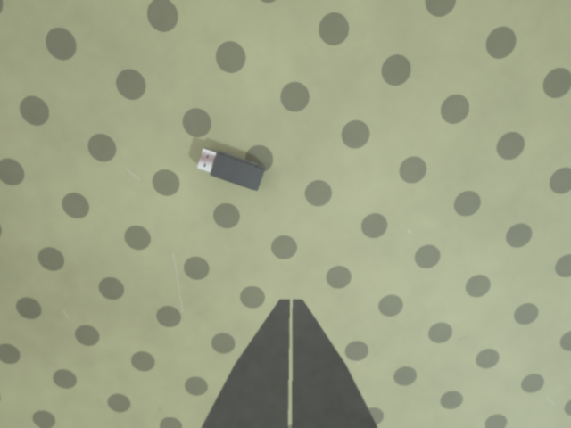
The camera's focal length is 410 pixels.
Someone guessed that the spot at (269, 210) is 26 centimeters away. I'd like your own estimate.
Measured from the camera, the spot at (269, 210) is 29 centimeters away.
